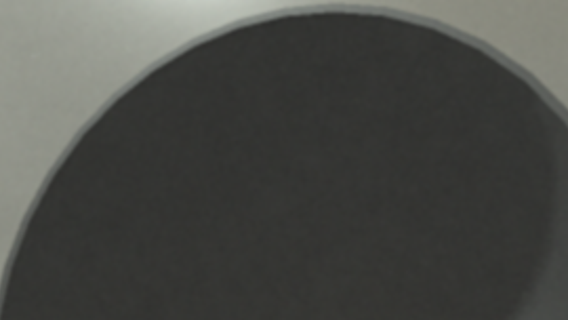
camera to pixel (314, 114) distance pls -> Approximately 31.3 centimetres.
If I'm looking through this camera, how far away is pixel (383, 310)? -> Approximately 31.1 centimetres.
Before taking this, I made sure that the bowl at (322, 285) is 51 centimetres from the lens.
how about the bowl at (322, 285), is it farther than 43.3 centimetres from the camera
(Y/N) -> Y.
